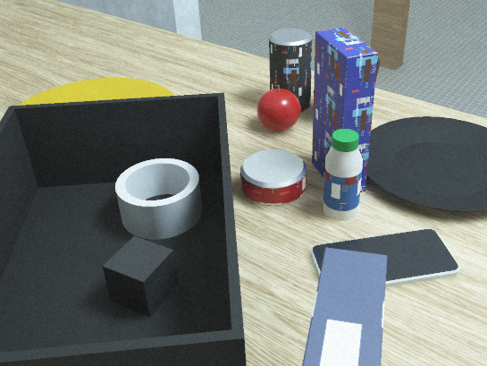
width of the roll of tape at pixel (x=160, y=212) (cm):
9.3
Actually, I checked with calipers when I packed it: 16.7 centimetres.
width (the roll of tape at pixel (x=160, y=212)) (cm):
16.7
